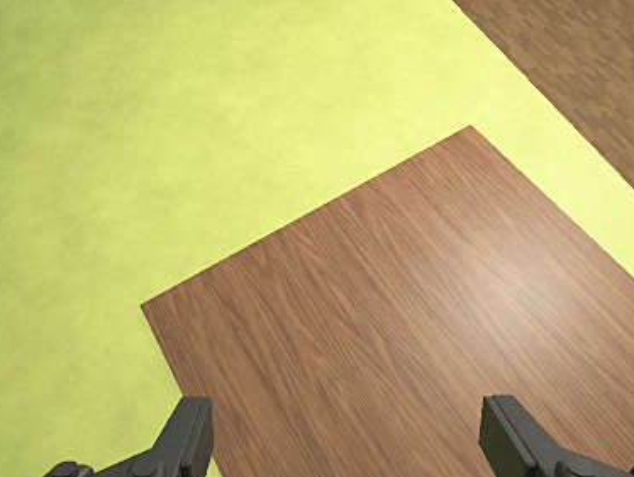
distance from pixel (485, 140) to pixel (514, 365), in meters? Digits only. 0.234
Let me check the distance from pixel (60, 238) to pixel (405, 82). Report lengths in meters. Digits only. 0.402
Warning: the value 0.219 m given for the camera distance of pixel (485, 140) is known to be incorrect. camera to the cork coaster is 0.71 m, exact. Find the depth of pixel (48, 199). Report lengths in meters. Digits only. 0.535
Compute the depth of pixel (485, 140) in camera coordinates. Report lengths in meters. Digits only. 0.542
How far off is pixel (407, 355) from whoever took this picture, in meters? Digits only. 0.429
